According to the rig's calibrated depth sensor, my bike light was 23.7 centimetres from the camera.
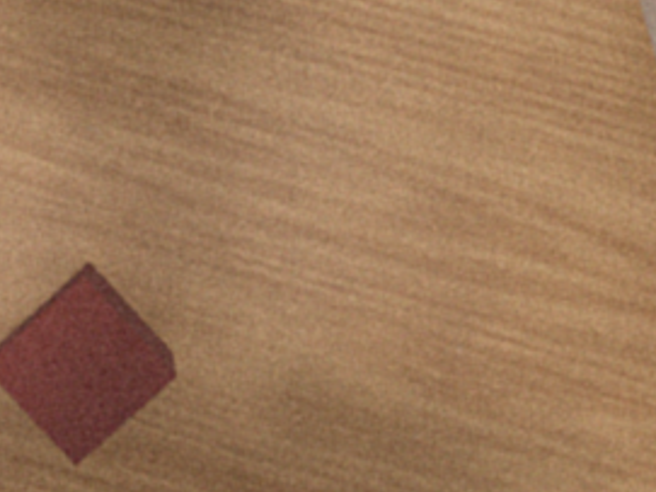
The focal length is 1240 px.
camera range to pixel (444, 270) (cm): 32.9
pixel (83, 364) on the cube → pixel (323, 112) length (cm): 8.9
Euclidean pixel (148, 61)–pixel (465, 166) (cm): 8.4
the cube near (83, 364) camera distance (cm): 28.5
